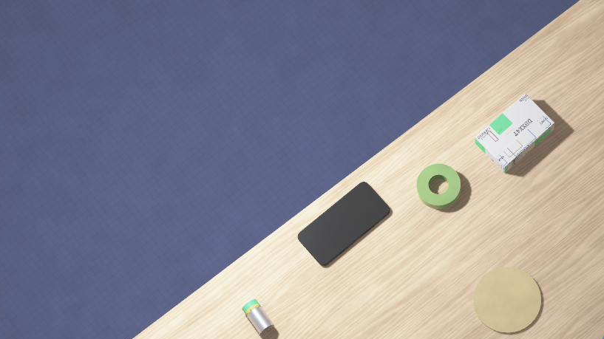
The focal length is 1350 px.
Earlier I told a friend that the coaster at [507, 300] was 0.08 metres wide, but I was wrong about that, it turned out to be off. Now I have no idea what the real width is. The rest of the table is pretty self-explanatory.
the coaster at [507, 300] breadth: 0.1 metres.
